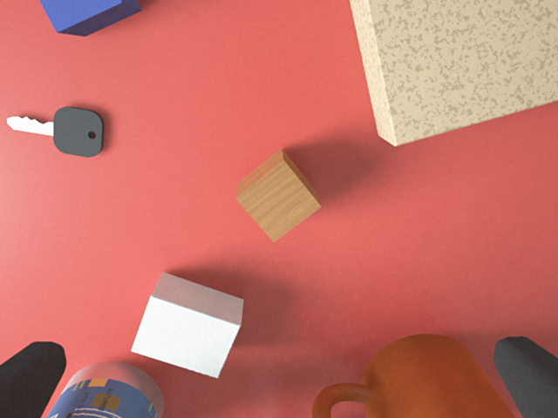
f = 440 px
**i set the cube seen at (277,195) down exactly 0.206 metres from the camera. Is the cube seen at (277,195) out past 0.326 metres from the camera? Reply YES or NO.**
NO.

